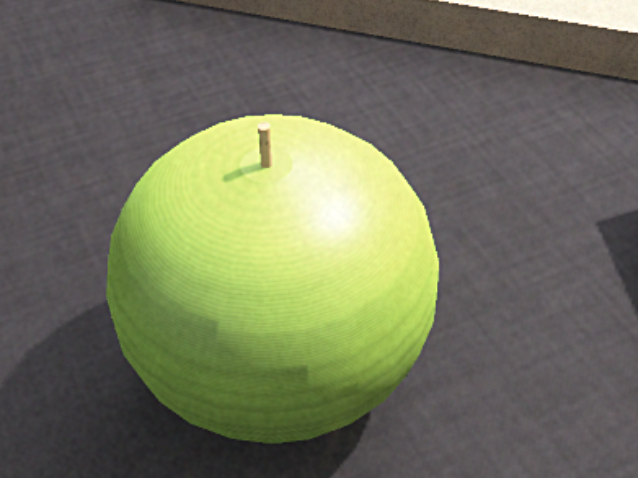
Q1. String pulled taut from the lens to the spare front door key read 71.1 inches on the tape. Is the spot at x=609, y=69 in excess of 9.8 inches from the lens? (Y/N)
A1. Y

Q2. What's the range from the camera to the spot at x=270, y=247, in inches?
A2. I'd estimate 7.2 inches.

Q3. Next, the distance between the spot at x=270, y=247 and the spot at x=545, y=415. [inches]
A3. About 3.6 inches, straight-line.

